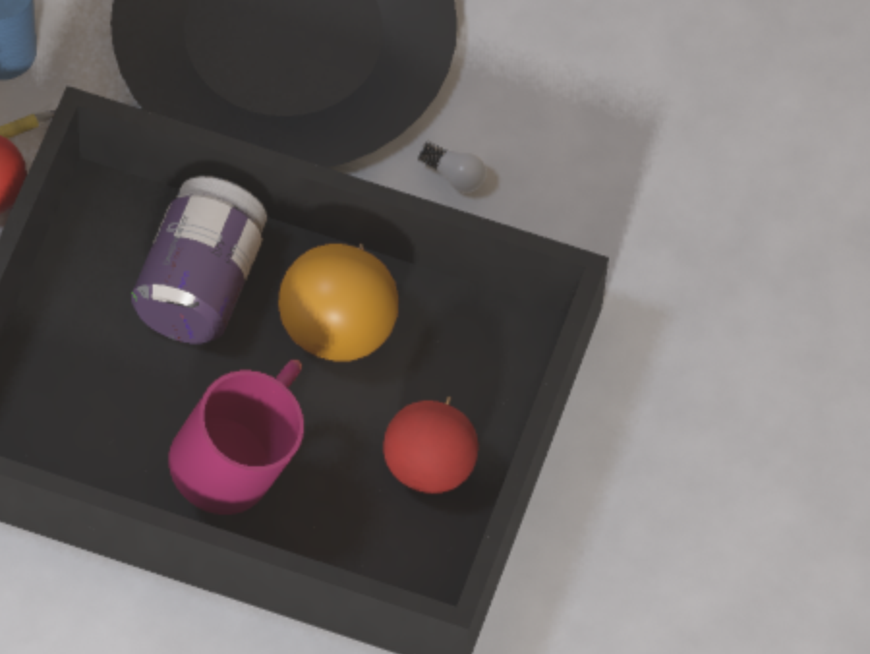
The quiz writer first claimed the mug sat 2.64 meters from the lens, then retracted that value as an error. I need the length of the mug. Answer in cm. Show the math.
Depth ≈ 337.5 cm
Edge pixels: (190, 502), (297, 359)
Apparent span = √((297 − 190)² + (502 − 359)²) = 179 px
Focal length ≈ 5000 px
Real span = depth × apparent span / focal length = 337.5 × 179 / 5000 = 12.1 cm
